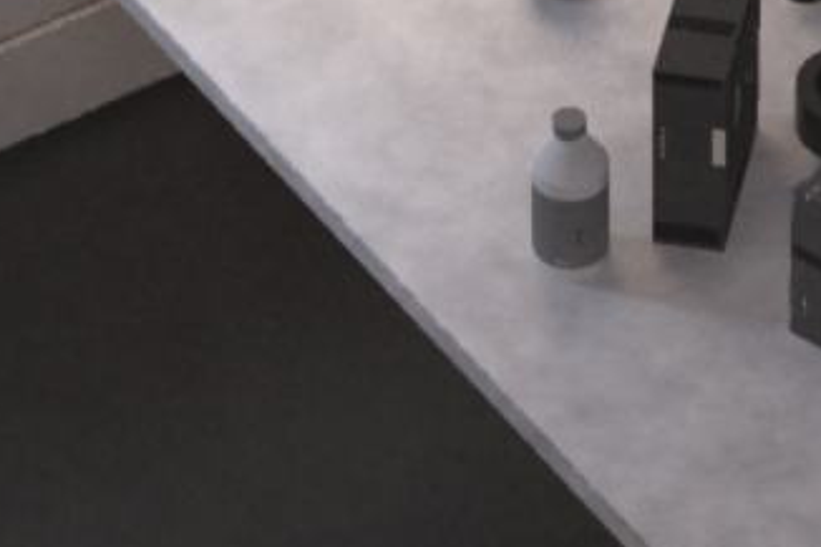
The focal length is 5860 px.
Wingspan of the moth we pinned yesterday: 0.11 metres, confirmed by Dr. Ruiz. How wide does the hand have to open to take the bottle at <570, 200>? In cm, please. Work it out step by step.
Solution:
Depth ≈ 505.5 cm
Edge pixels: (532, 194), (608, 194)
Apparent size = 608 - 532 = 76 px
True size = depth · apparent size / focal length = 505.5 · 76 / 5860 = 6.6 cm
